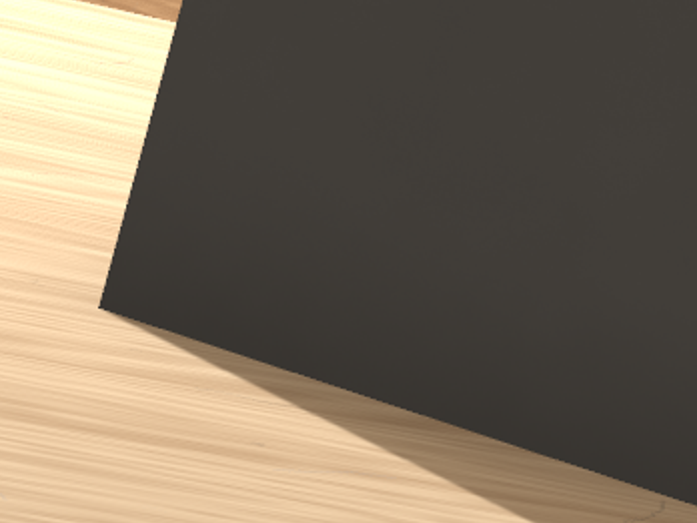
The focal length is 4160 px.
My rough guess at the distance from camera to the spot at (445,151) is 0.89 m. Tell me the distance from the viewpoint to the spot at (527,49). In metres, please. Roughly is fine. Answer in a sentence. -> I'd say 0.83 m.
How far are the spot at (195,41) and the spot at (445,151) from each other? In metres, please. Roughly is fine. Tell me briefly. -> Approximately 0.06 m.
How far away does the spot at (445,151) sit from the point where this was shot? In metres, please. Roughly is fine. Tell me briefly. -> Looks like 0.84 m.
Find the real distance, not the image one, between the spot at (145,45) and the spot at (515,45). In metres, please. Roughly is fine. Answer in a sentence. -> I'd say 0.39 m.
